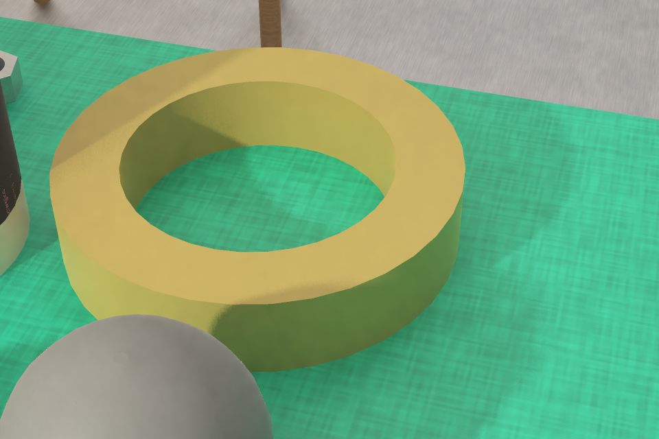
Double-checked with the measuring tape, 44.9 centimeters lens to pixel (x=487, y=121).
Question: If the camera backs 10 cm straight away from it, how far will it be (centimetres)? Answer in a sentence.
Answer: It works out to 54.9 cm.

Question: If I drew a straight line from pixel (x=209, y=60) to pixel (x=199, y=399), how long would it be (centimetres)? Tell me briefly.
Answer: Straight line: 19 cm.

